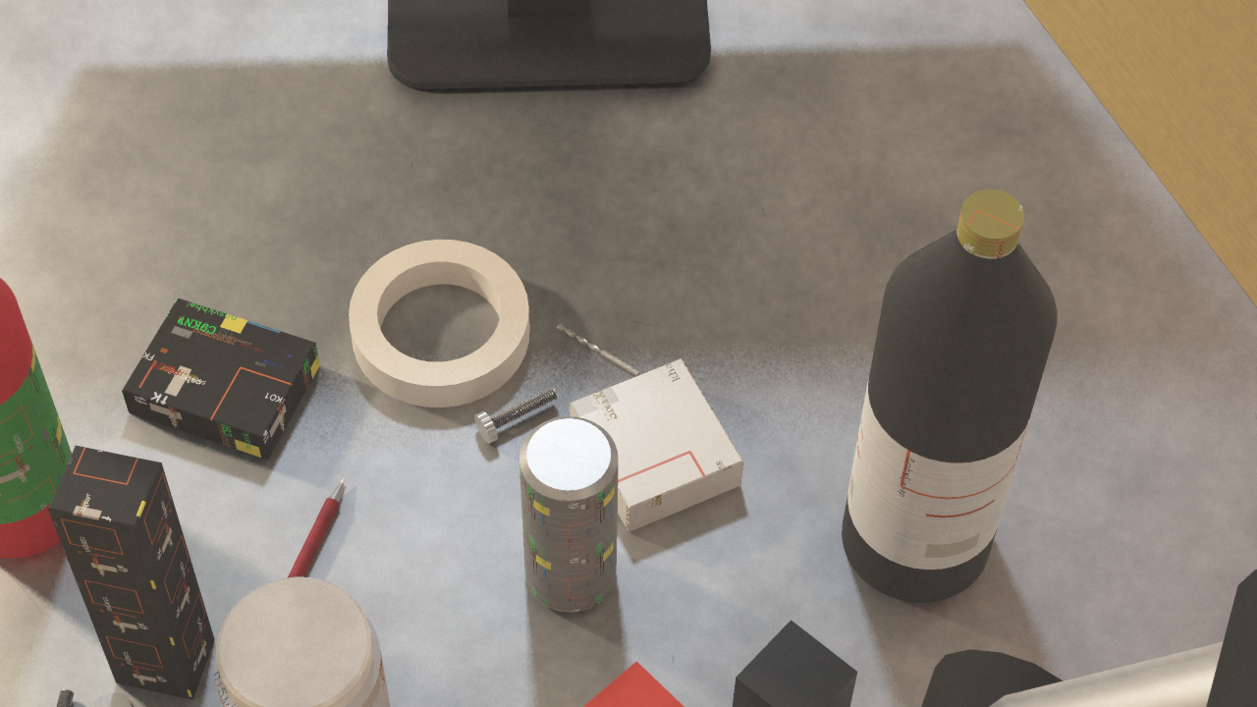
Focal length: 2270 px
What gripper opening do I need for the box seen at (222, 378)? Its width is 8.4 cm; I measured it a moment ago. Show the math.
Physical size = 8.4 cm, as given
Answer: 8.4 cm
